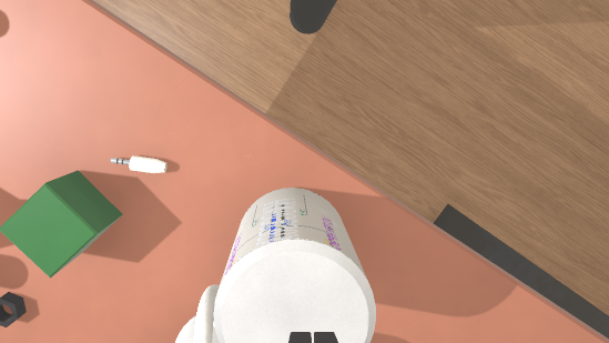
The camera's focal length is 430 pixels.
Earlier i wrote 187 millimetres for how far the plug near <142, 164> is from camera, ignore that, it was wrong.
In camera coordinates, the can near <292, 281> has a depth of 190 millimetres.
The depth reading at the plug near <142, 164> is 277 millimetres.
